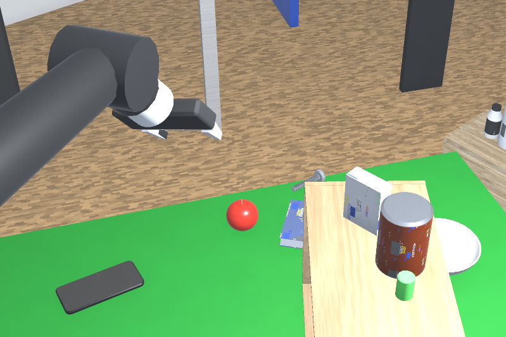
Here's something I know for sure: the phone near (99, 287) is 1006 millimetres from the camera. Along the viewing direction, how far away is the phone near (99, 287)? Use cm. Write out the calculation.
Distance = 100.6 cm (as stated)
So the depth is 100.6 cm.
